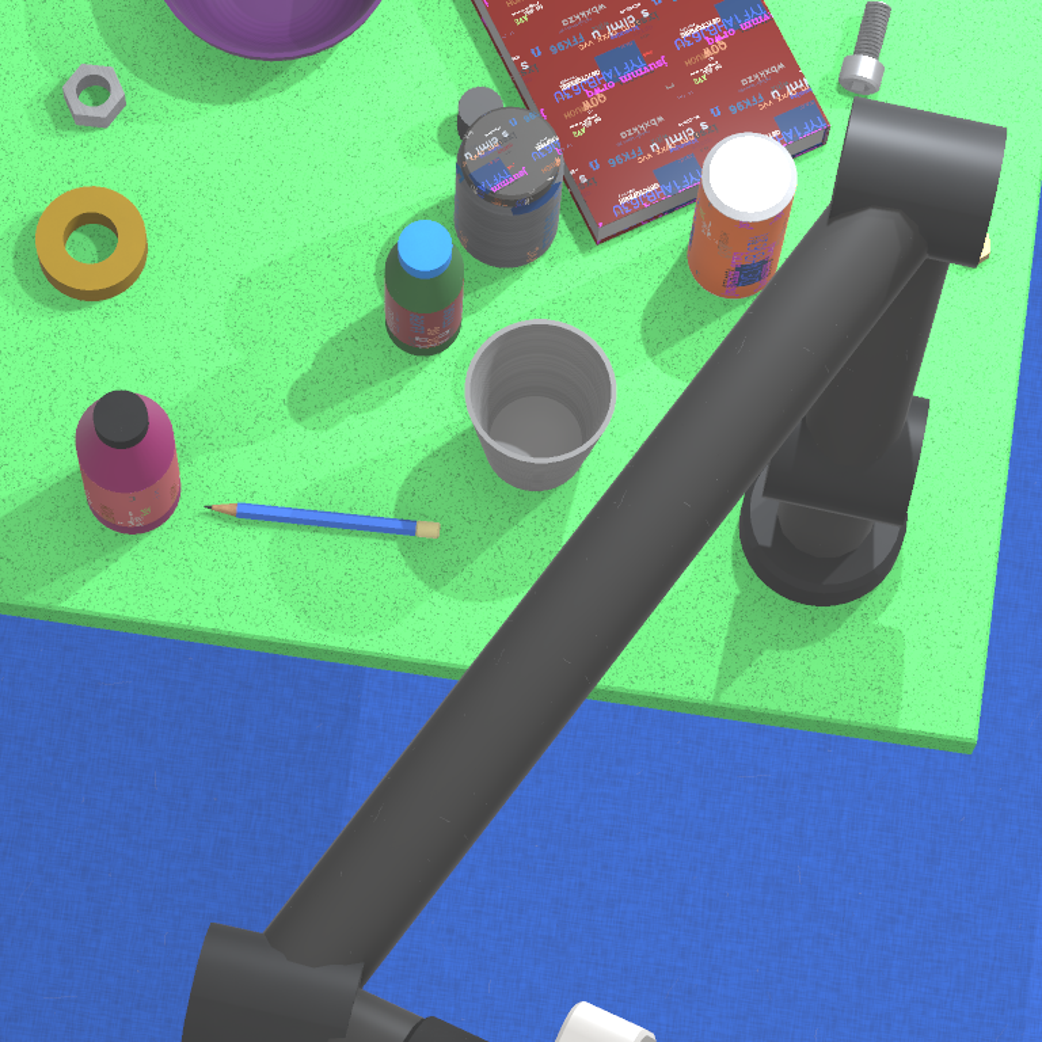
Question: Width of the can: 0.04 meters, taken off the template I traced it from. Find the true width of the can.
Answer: 0.04 meters

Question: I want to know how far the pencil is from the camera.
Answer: 2 meters

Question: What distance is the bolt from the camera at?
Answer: 2.06 meters

